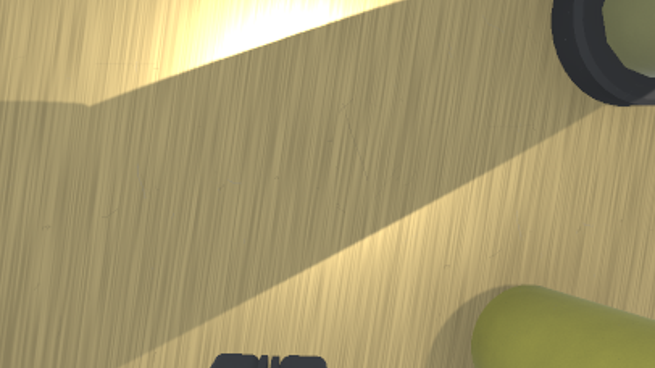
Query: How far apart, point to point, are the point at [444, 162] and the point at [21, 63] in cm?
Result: 19.9 cm.
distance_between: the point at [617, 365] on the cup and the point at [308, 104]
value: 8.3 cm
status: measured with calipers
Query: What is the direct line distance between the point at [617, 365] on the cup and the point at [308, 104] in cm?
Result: 8.3 cm.
